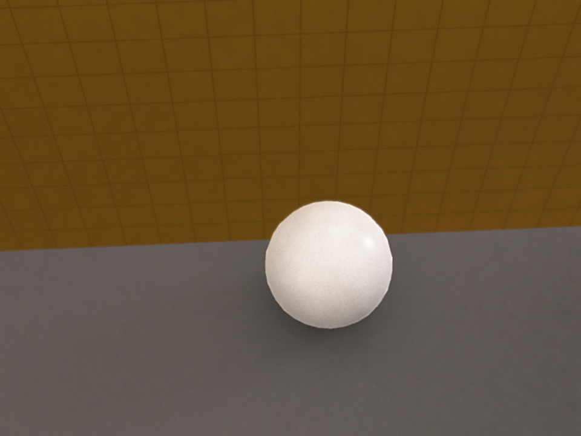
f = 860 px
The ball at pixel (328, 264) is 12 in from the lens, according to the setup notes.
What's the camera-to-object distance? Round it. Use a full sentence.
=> The ball at pixel (328, 264) is at a depth of 12 in.
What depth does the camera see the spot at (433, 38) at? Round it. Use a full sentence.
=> The camera sees the spot at (433, 38) at a depth of 26 in.
